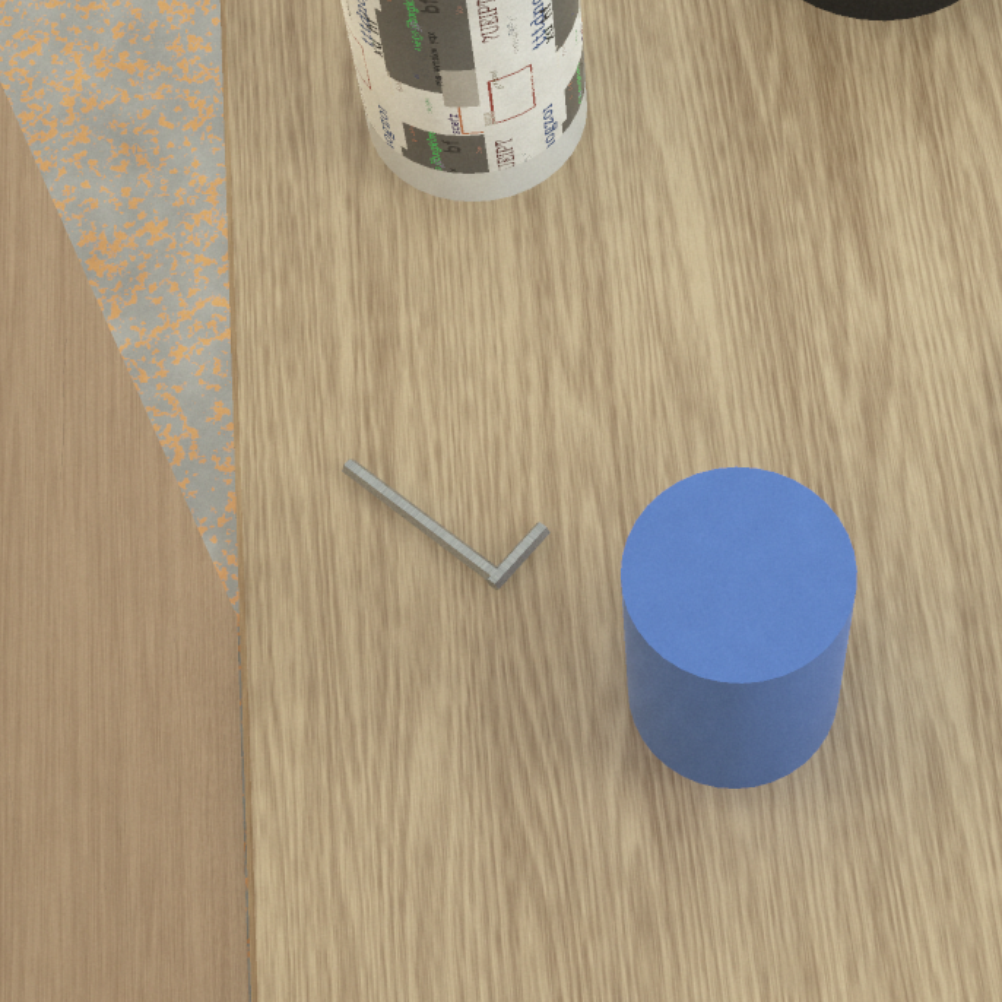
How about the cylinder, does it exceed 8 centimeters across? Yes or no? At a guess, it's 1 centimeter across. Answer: no
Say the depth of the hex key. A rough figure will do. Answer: 64 centimeters
